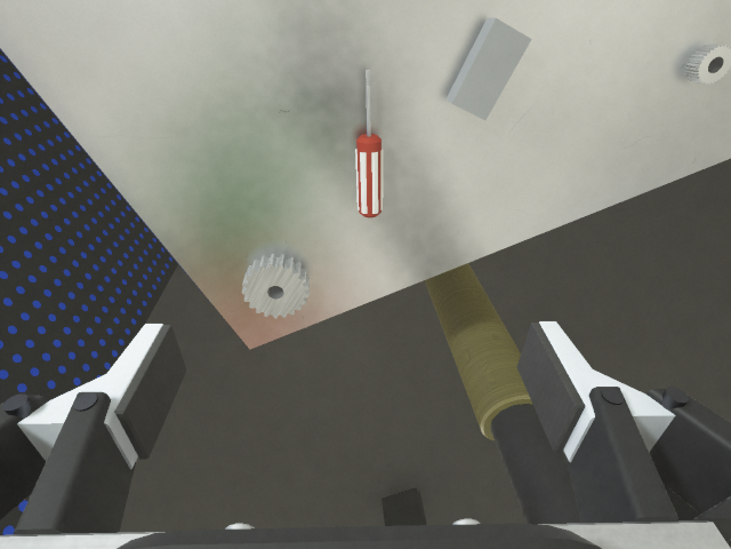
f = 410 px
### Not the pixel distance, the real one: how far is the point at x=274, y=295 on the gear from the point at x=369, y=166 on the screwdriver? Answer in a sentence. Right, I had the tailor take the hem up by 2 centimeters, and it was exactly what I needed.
The segment joining the point at x=274, y=295 on the gear and the point at x=369, y=166 on the screwdriver has a length of 14.9 centimeters.

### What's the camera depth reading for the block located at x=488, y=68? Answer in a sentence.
The distance from the camera to the block located at x=488, y=68 is 28.6 centimeters.

